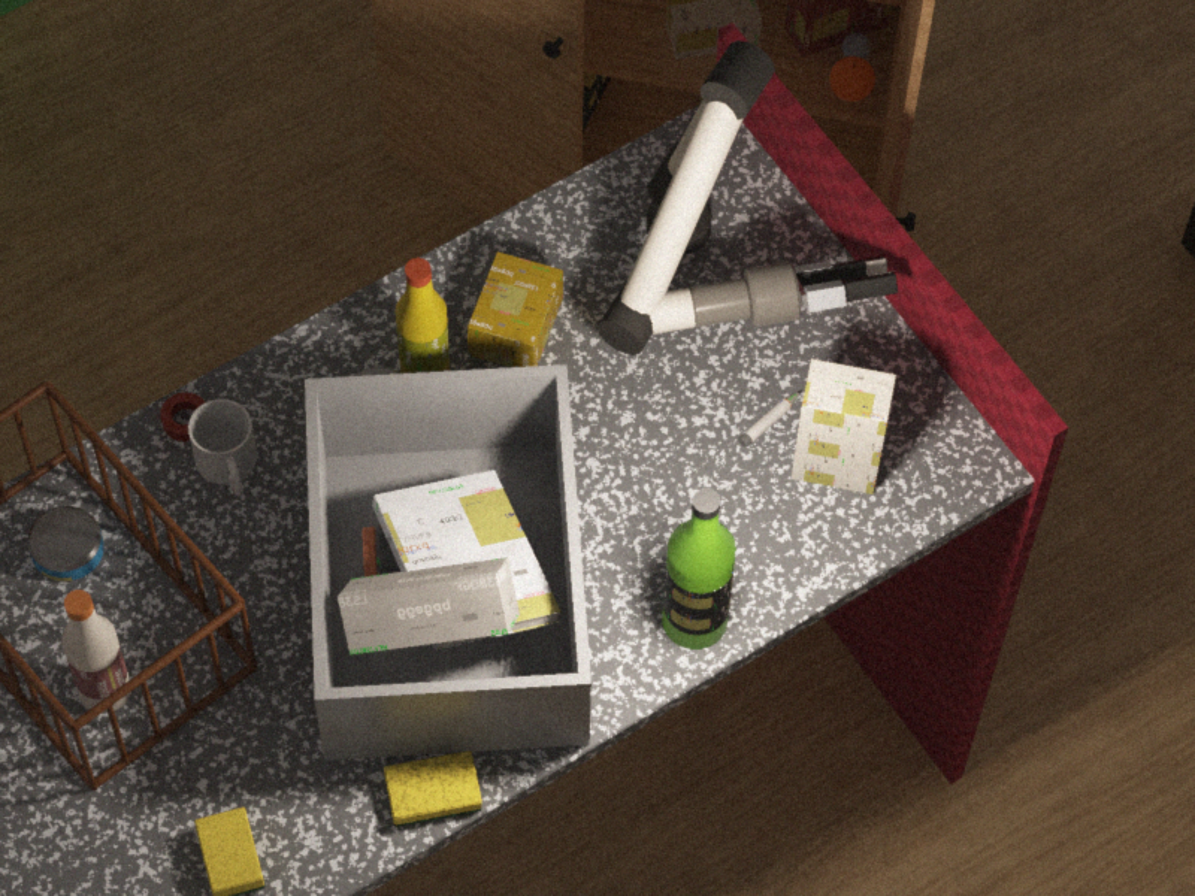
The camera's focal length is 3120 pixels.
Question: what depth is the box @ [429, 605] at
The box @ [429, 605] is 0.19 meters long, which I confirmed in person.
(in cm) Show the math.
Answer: True size ≈ 19.0 cm (your figure)
Edges: (342, 618), (515, 594)
Size in pixels = √((515 - 342)² + (618 - 594)²) = 175 px
Depth = focal length · true size / size in pixels = 3120 · 19.0 / 175 = 338.7 cm
